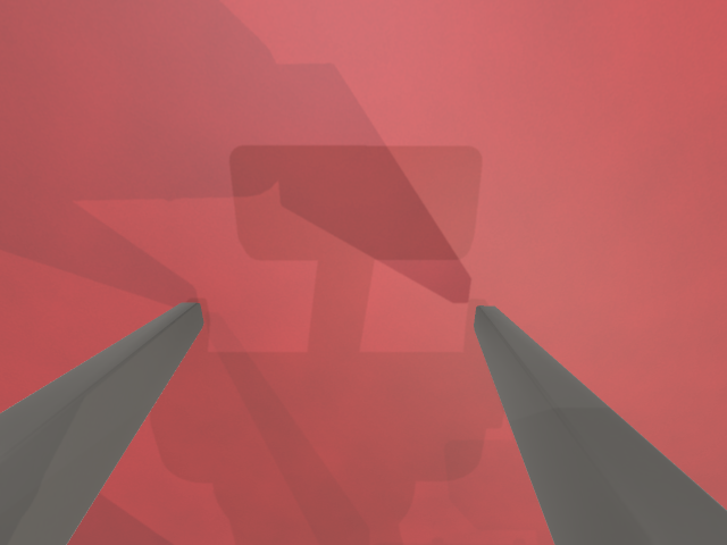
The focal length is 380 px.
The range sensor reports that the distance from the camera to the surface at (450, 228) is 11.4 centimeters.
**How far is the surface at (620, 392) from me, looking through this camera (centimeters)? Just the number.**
14.1

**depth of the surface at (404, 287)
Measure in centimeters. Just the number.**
12.2

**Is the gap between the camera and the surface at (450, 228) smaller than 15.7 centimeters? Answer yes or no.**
yes

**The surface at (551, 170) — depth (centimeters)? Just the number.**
10.8

